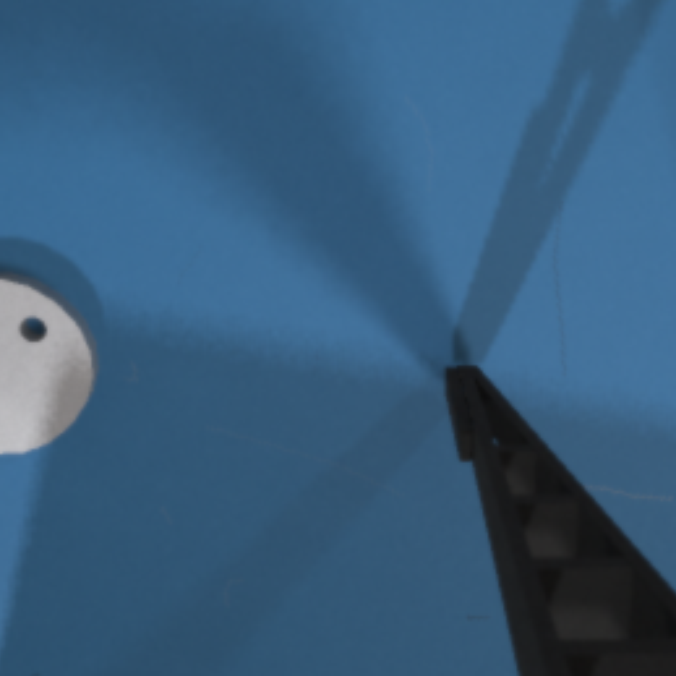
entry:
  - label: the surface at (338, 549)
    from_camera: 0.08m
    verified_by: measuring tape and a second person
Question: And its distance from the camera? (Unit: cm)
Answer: 8

